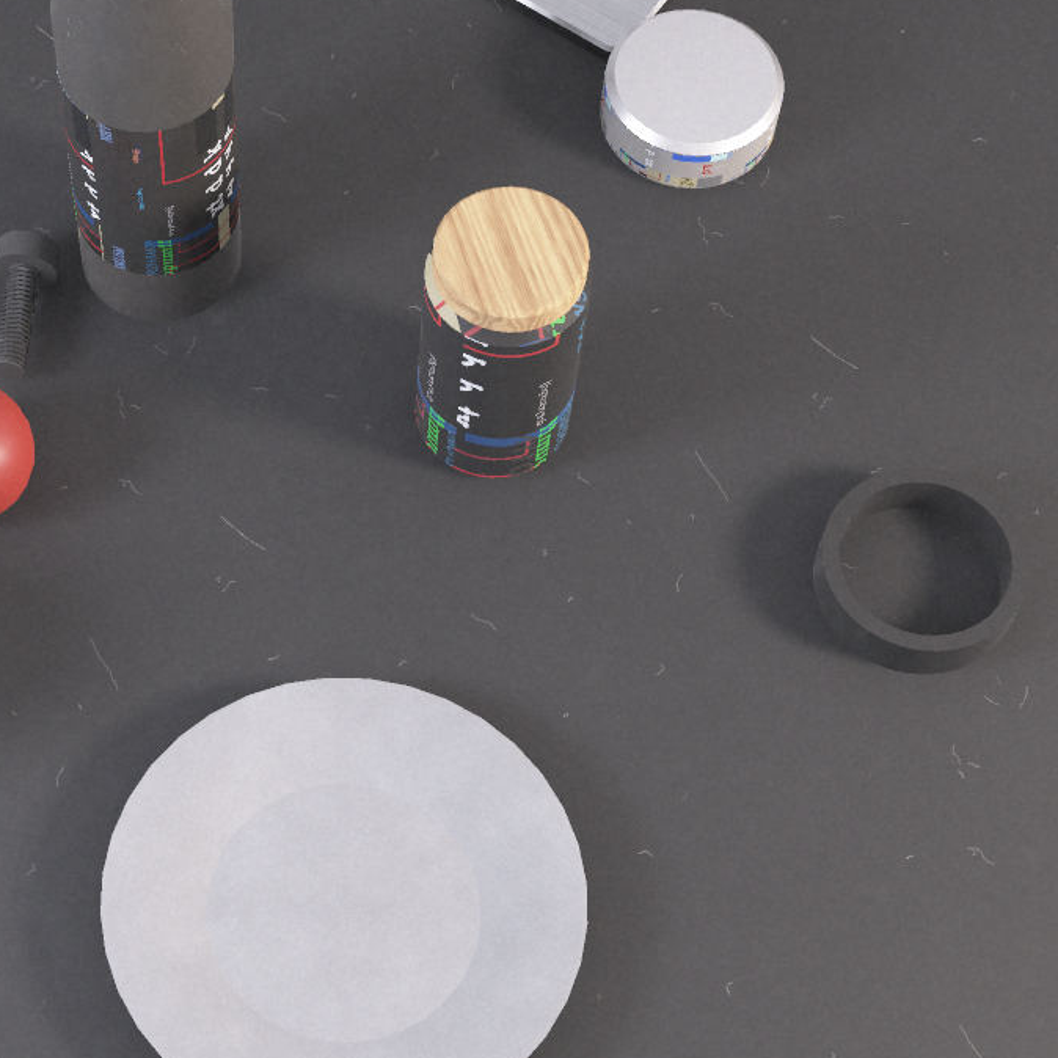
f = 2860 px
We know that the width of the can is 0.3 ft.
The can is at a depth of 4.9 ft.
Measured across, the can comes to 0.3 ft.
